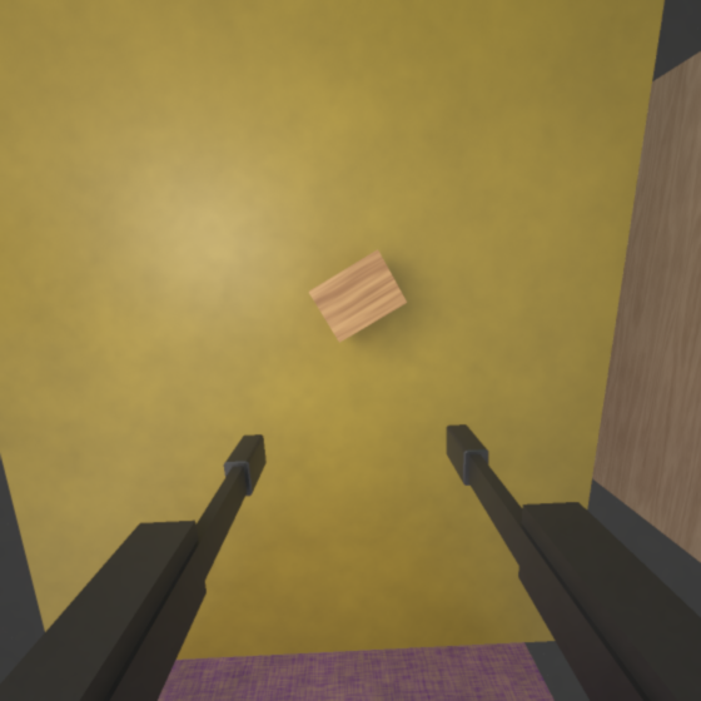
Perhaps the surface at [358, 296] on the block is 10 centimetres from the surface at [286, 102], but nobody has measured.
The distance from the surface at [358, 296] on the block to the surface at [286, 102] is 16.4 centimetres.
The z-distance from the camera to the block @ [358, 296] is 23.4 centimetres.
